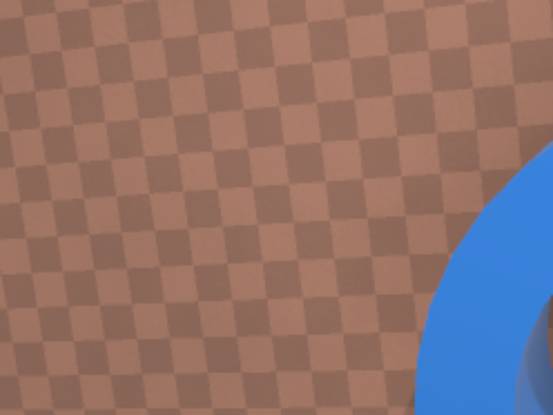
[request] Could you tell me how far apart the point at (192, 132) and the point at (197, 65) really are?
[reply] 1.5cm.
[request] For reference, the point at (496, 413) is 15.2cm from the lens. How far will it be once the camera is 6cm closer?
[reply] 9.2cm.
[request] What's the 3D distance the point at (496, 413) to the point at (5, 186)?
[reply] 13.1cm.
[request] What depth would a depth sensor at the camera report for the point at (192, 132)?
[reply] 21.5cm.
